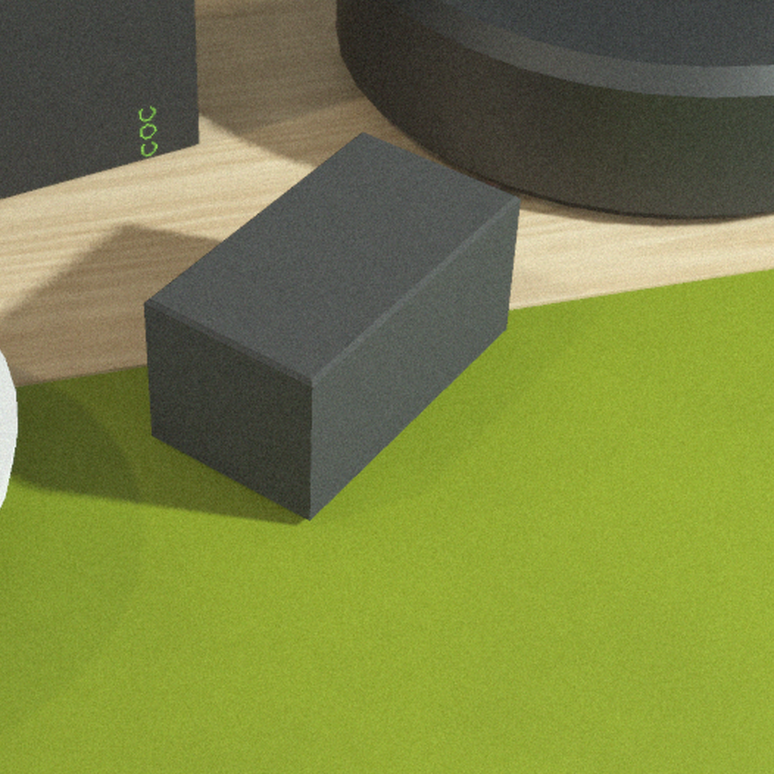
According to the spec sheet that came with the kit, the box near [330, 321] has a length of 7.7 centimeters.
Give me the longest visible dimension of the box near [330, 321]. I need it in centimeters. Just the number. 7.7
